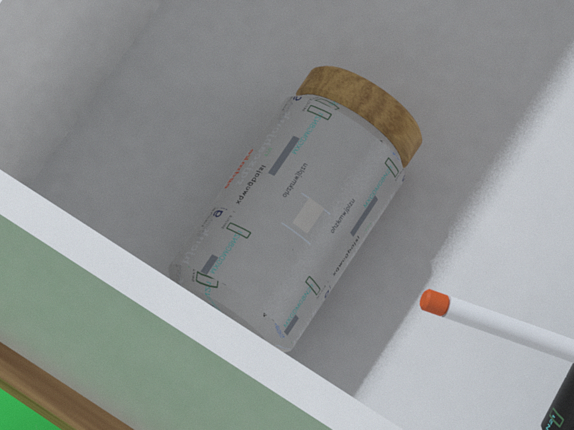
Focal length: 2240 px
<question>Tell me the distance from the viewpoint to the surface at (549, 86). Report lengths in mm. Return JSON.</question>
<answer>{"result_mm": 994}</answer>
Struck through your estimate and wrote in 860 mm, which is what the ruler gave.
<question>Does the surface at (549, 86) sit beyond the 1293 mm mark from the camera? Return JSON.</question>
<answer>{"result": false}</answer>
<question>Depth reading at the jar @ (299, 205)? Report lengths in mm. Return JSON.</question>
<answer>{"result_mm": 784}</answer>
